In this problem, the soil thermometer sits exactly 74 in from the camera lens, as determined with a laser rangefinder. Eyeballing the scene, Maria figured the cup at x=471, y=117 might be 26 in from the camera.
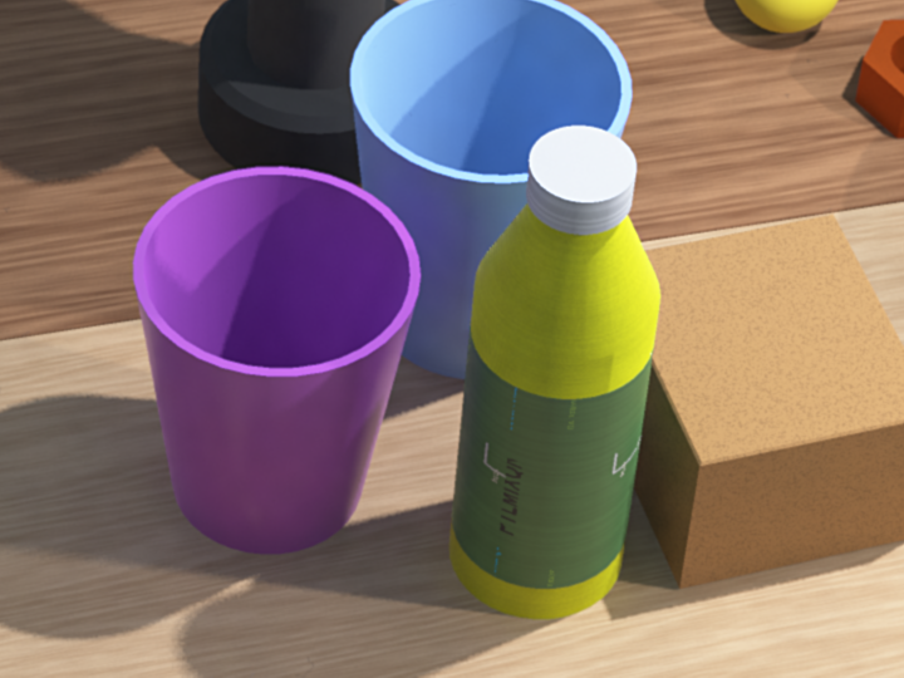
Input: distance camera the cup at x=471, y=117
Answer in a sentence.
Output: The camera sees the cup at x=471, y=117 at a depth of 50.7 in.
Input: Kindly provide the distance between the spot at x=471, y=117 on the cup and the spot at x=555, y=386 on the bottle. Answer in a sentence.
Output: The segment joining the spot at x=471, y=117 on the cup and the spot at x=555, y=386 on the bottle has a length of 6.7 in.
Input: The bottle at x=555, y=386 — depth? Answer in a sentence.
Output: The range from the camera to the bottle at x=555, y=386 is 44.9 in.
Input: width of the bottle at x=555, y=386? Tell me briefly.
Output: In reality, the bottle at x=555, y=386 is 2.1 in wide.
